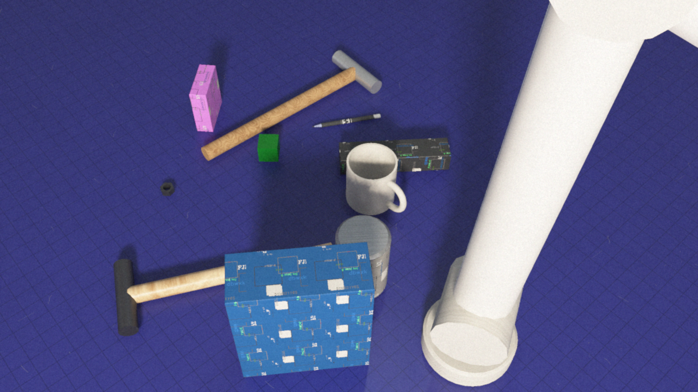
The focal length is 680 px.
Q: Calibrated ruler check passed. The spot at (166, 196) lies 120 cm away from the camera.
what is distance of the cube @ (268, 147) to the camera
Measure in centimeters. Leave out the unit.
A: 122.8
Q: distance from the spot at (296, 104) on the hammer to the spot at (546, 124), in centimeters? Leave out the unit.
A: 76.8
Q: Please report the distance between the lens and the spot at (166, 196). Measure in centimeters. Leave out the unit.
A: 120
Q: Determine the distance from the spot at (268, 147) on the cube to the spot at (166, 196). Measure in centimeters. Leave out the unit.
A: 20
